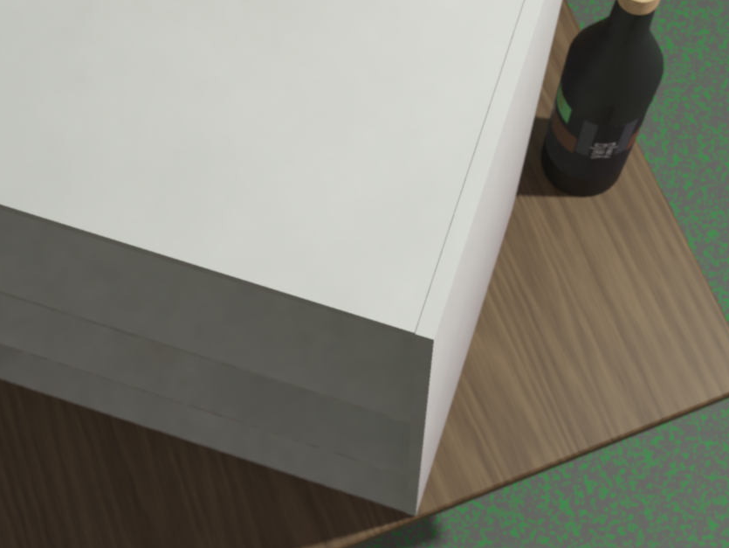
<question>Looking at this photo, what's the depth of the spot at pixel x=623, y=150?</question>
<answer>That's 1049 millimetres.</answer>
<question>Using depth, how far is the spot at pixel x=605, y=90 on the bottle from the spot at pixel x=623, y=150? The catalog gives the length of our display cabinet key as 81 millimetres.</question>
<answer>Approximately 115 millimetres.</answer>
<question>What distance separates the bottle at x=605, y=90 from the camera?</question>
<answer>I'd estimate 946 millimetres.</answer>
